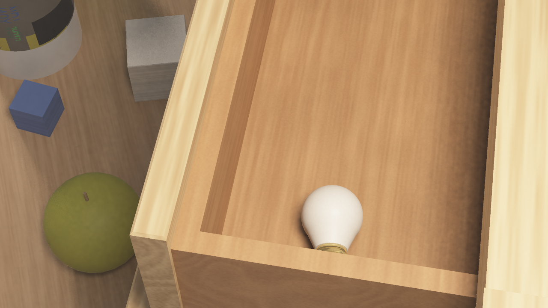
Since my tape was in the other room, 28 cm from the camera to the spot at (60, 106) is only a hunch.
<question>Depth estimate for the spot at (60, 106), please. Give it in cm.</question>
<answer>roughly 81.1 cm</answer>
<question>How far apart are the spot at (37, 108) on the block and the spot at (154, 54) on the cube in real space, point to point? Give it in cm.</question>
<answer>roughly 10.4 cm</answer>
